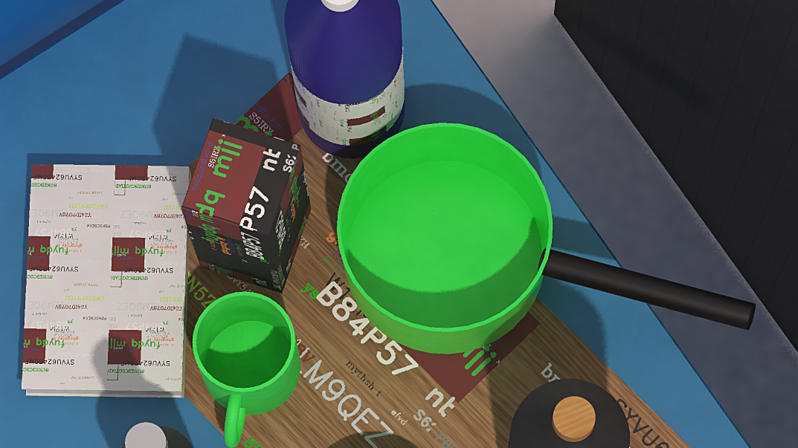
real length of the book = 0.6 feet.
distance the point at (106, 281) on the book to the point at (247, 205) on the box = 0.7 feet.
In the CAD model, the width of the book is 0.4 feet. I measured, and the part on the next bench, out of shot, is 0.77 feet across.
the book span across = 0.4 feet.
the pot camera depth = 7.8 feet.
